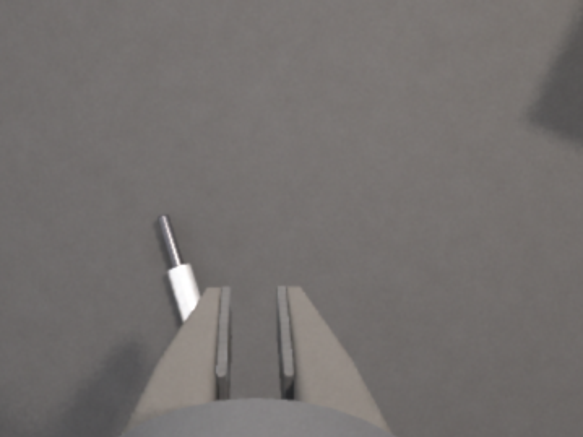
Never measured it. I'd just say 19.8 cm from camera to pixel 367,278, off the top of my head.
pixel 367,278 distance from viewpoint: 20 cm
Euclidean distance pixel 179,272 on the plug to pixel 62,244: 4.8 cm
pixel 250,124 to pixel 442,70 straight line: 6.3 cm
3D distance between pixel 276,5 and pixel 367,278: 9.5 cm
